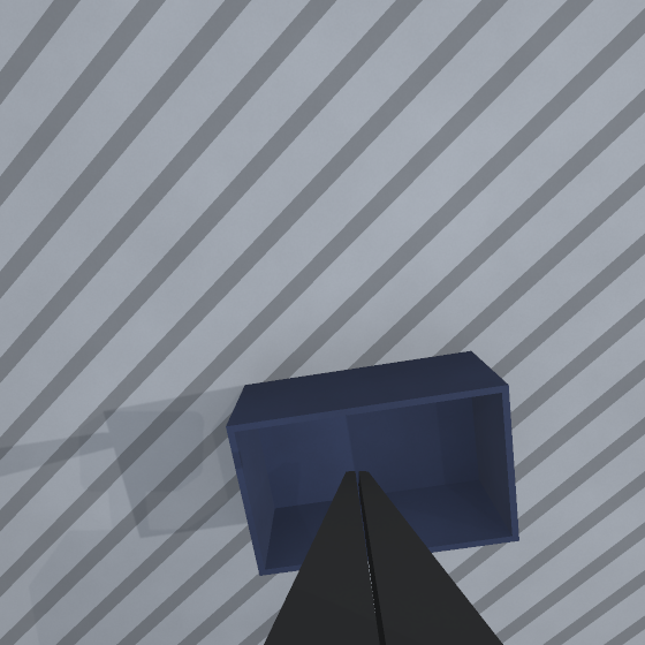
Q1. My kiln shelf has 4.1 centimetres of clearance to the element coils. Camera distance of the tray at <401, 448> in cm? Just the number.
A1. 19.9

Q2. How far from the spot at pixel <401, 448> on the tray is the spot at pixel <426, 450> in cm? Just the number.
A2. 1.1

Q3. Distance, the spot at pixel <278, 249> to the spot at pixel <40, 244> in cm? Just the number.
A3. 9.5

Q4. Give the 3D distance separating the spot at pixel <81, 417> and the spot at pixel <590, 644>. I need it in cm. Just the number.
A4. 27

